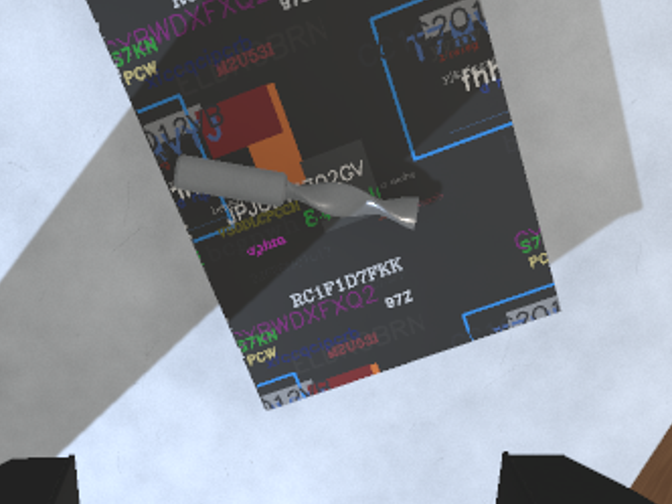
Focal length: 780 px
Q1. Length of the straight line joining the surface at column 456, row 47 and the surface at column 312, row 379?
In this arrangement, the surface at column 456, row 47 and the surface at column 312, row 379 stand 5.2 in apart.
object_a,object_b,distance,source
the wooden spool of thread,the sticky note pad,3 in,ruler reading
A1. 5.2 in

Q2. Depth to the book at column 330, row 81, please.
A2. 10.6 in

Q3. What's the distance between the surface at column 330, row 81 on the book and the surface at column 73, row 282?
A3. 5.4 in

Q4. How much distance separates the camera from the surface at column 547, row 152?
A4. 12.5 in

